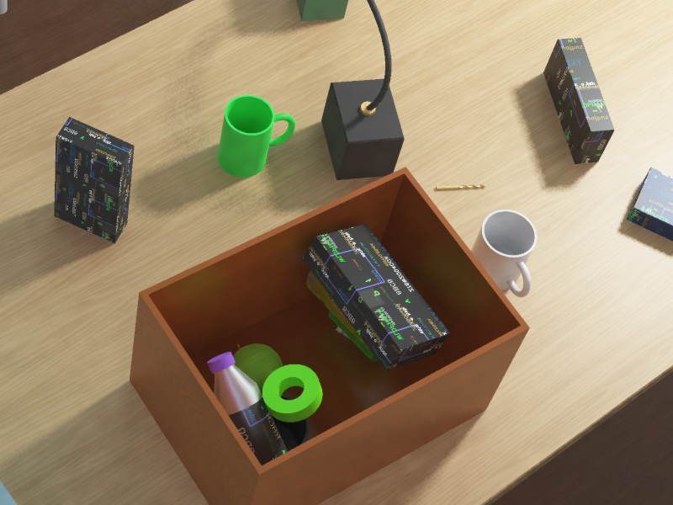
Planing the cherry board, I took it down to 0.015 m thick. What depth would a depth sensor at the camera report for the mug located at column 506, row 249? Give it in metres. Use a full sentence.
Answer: The camera sees the mug located at column 506, row 249 at a depth of 2.21 m.
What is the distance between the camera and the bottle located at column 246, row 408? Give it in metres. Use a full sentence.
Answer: The z-distance from the camera to the bottle located at column 246, row 408 is 1.84 m.
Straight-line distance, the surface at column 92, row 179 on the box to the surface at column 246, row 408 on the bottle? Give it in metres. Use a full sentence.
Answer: Taking depth into account, the surface at column 92, row 179 on the box and the surface at column 246, row 408 on the bottle are 0.39 m apart.
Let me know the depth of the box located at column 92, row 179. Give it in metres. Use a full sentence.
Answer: The box located at column 92, row 179 sits 2.02 m from the camera.
